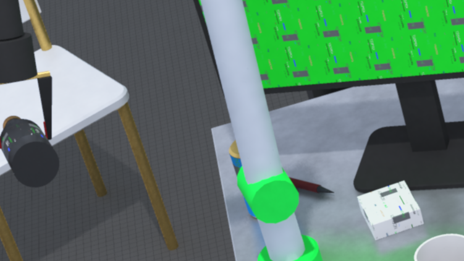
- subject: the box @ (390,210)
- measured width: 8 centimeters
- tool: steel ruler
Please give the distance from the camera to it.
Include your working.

Real size = 8.0 cm (from the question)
Edge pixels: (365, 218), (415, 201)
Size in the image = sqrt((415 - 365)**2 + (218 - 201)**2) = 53 px
Focal length ~ 1630 px
Depth = focal length * real size / size in the image = 1630 * 8.0 / 53 = 246.0 cm
